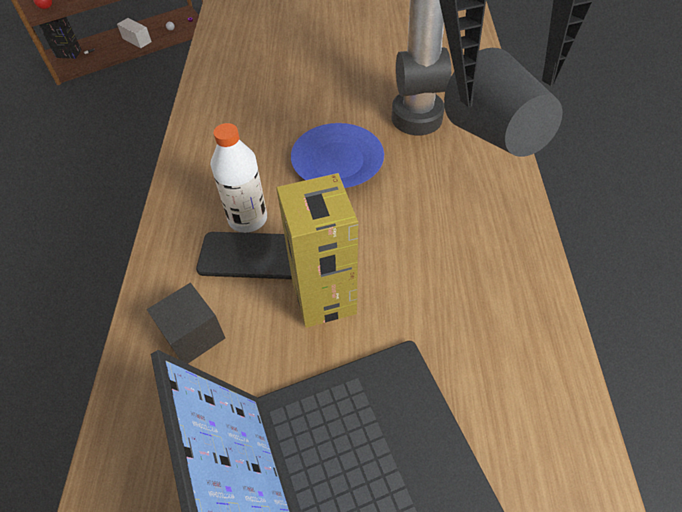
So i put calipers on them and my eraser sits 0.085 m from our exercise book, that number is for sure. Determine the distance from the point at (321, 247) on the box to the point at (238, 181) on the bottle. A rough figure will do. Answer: 0.2 m
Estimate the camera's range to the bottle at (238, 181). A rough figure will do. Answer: 0.69 m
